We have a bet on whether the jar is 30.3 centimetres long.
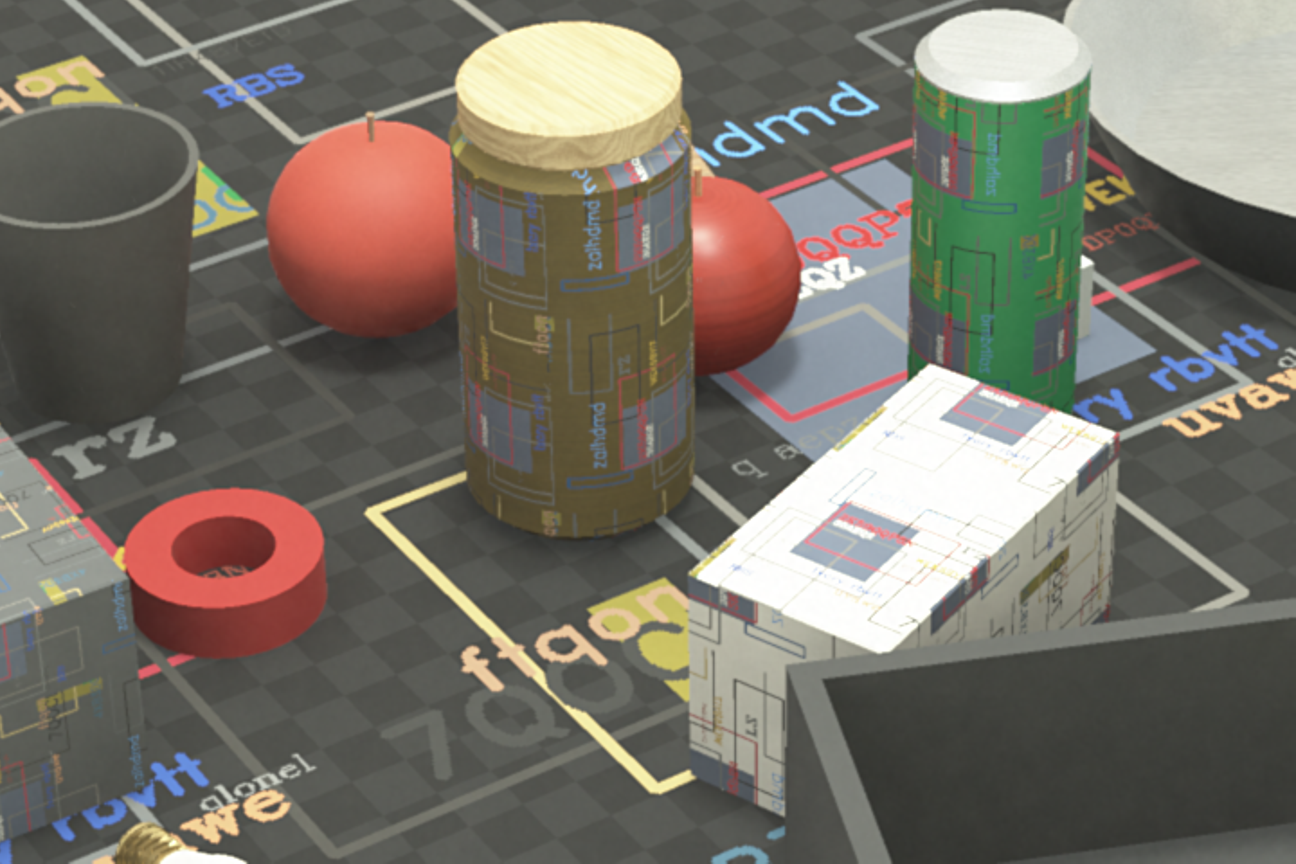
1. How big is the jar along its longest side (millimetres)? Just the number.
159
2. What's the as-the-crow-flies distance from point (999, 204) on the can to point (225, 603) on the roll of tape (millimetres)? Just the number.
263
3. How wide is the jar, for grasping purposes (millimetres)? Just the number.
70
